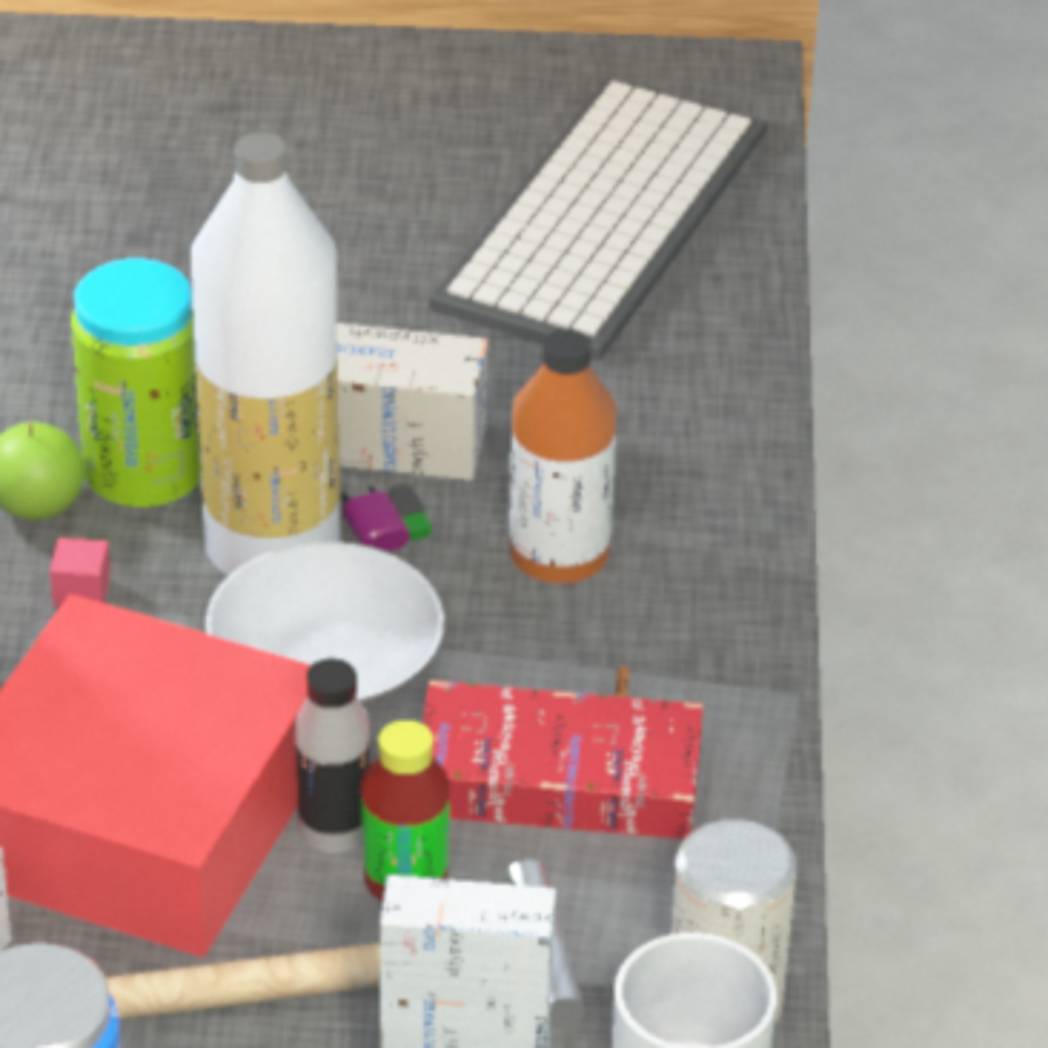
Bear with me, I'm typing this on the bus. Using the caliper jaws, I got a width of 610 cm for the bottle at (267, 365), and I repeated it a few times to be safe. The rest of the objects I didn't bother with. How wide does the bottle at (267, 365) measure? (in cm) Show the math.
610 cm can't be right, so I'll go by the picture.
Distance from the camera ≈ 235.1 cm
Endpoints: (199, 355), (336, 349)
Size in the image = √((336 - 199)² + (355 - 349)²) = 137 px
Focal length ≈ 3820 px
Real size = distance from the camera · size in the image / focal length = 235.1 · 137 / 3820 = 8.4 cm
